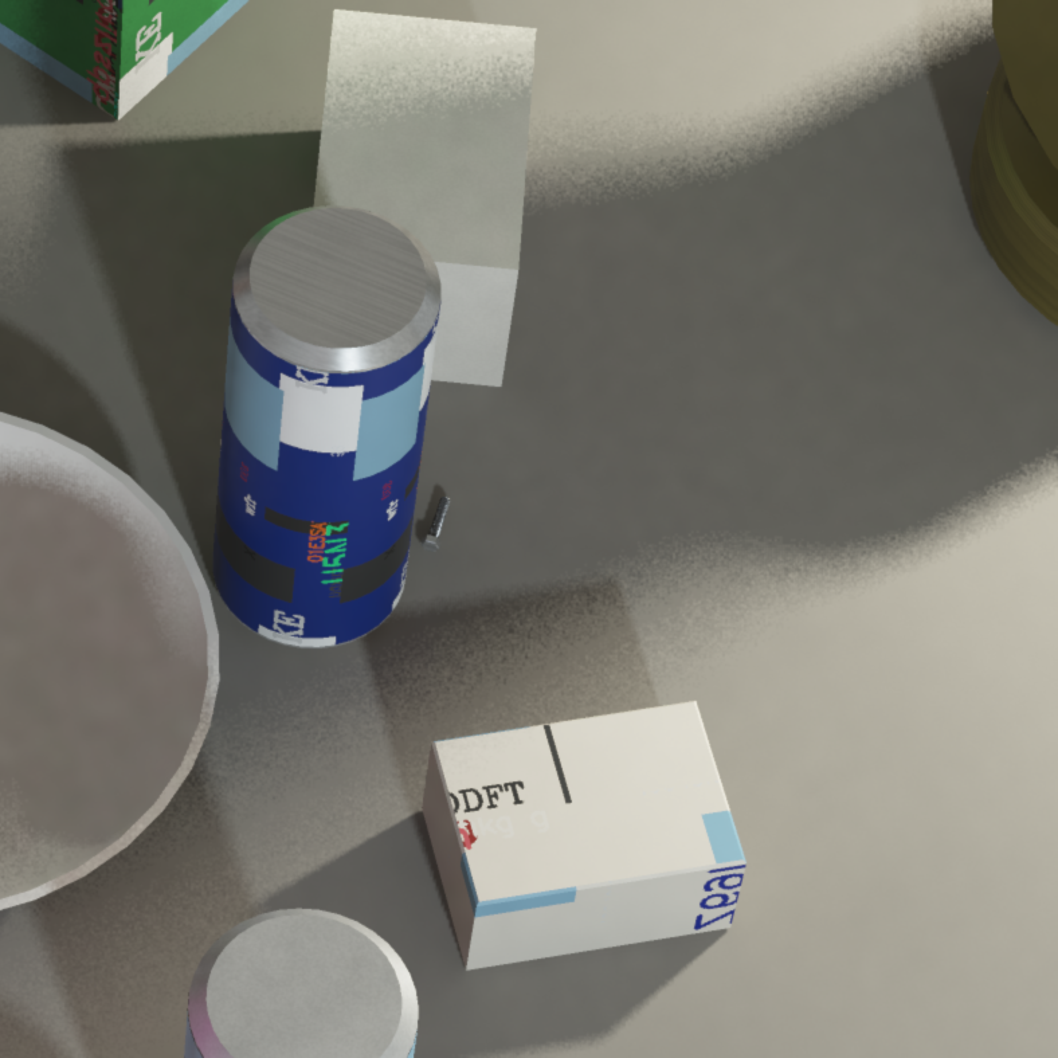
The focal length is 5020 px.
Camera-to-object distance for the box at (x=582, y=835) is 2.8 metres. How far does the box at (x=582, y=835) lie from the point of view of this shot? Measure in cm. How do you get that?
Distance ≈ 280.0 cm (your figure)
No estimate is needed, so the answer is 280.0 cm.
